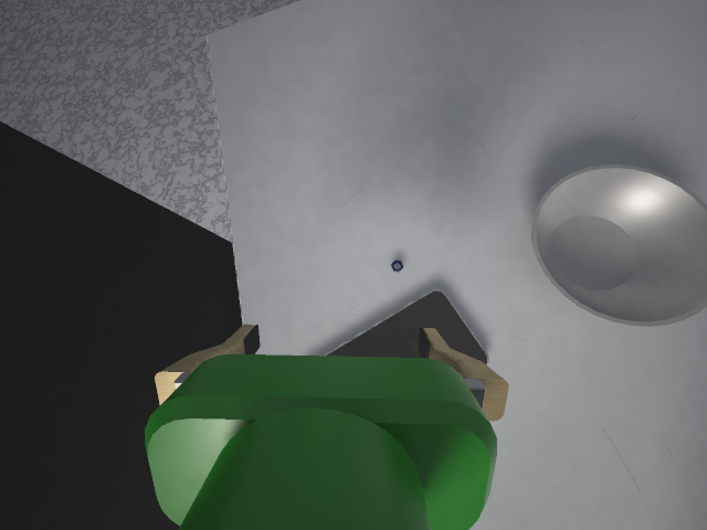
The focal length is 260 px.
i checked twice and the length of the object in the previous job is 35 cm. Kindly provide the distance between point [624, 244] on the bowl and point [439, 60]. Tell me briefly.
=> Somewhere around 25.3 cm.
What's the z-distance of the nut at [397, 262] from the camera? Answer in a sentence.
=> It's about 23.1 cm away.
